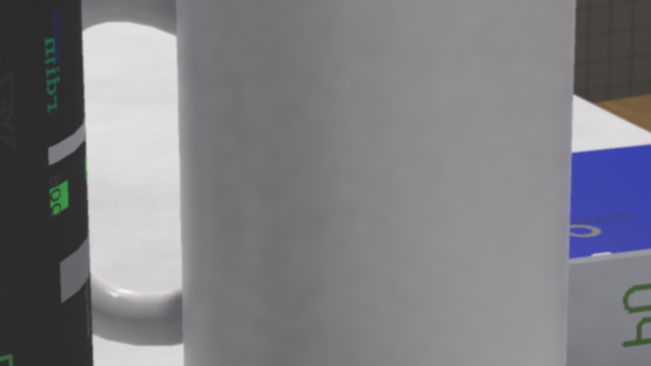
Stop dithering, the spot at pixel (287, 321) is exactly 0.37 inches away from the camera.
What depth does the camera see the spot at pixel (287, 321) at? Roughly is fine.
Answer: I think there's been a mix-up: it looks like 15 inches, not 0.37 inches.
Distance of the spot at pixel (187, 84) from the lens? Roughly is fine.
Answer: 15 inches
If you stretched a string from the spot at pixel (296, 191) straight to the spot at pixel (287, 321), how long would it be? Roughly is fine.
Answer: 1 inch
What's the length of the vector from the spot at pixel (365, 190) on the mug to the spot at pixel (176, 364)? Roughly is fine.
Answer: 4 inches
